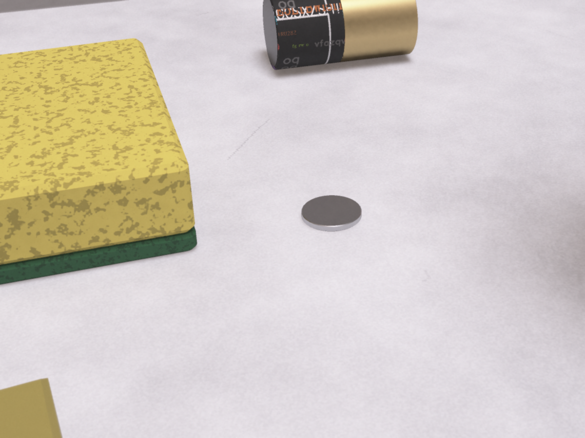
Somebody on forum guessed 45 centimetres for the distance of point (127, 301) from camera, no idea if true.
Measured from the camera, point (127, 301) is 24 centimetres away.
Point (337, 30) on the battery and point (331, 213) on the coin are 12 centimetres apart.
